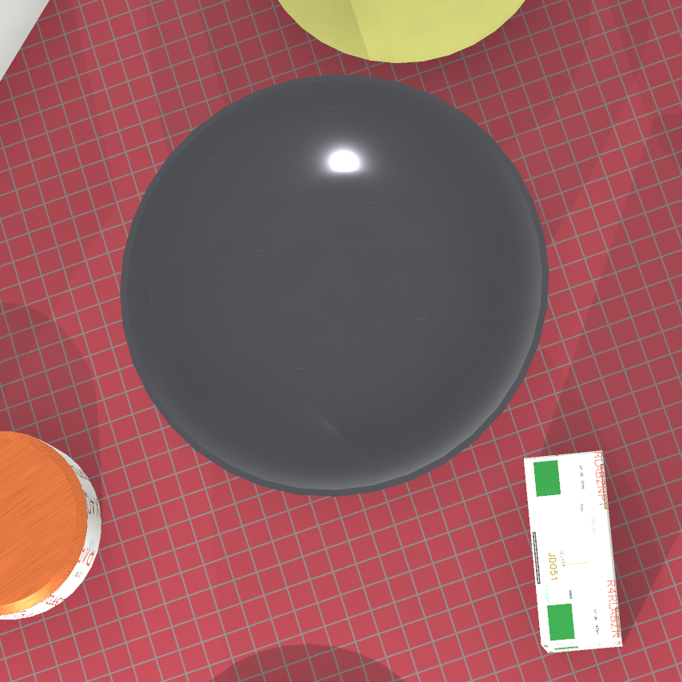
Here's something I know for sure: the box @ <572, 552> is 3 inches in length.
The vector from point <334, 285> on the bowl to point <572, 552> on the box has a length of 7 inches.
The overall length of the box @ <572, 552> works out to 3 inches.
